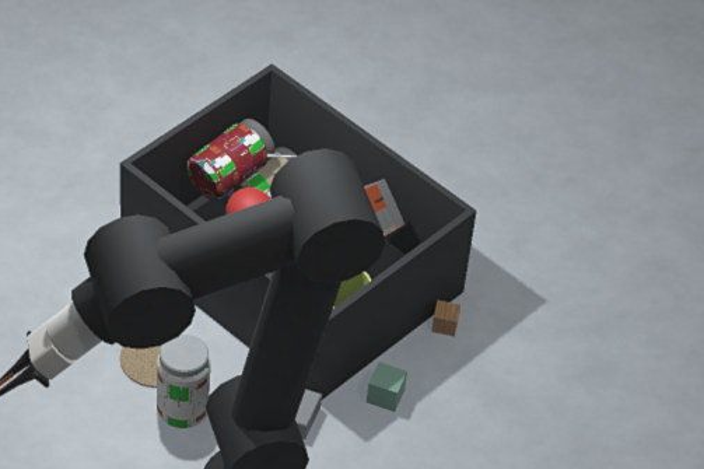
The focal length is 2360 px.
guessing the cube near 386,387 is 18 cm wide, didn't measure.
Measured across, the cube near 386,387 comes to 5 cm.
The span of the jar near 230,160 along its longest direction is 13 cm.
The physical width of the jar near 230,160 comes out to 7 cm.
